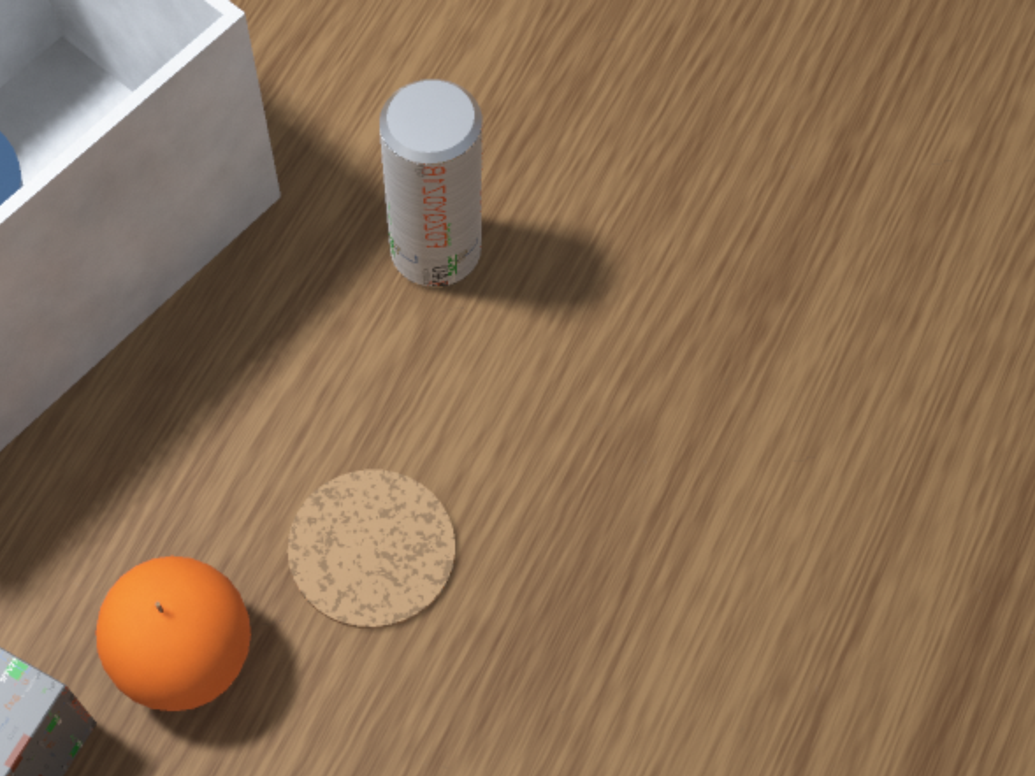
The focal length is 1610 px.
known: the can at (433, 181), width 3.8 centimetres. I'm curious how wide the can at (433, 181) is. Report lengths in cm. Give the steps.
Physical size ≈ 3.8 cm (given)
So the width is 3.8 cm.
